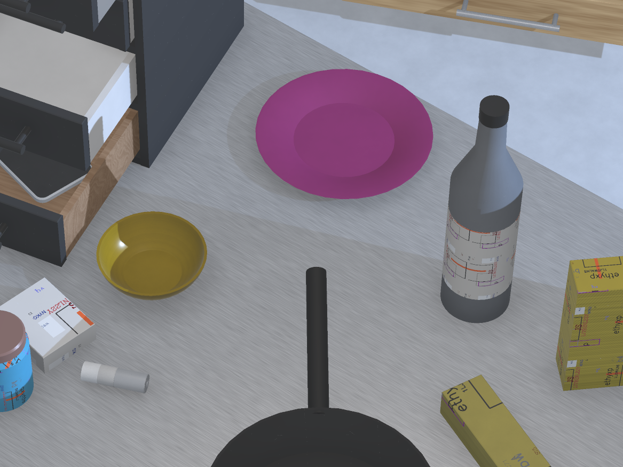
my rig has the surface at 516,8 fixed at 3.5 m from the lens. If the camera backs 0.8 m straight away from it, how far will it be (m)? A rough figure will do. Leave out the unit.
4.3
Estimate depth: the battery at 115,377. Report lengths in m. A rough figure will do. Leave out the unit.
2.3
